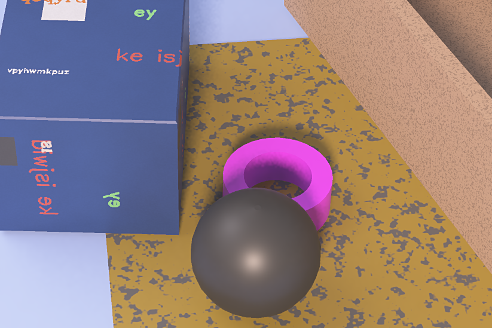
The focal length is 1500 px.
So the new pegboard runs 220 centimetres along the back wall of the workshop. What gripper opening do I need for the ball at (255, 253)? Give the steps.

Distance: about 64.1 cm
Endpoints: (191, 252), (320, 252)
Size in the image = 320 - 191 = 129 px
True size = distance * size in the image / focal length = 64.1 * 129 / 1500 = 5.5 cm
